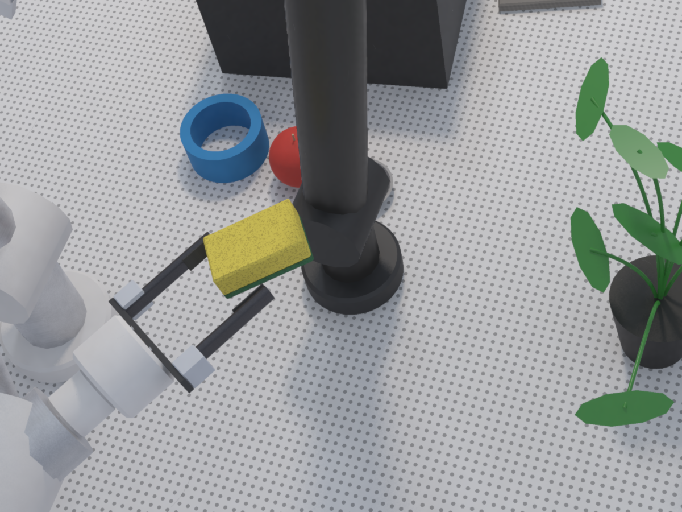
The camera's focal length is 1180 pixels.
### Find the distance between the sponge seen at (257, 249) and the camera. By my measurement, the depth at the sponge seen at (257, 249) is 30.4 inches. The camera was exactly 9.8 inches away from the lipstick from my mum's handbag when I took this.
30.4 inches

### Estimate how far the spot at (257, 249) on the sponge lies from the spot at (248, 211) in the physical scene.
10.7 inches

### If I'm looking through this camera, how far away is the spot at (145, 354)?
29.3 inches

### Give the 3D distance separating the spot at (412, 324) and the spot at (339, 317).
2.4 inches

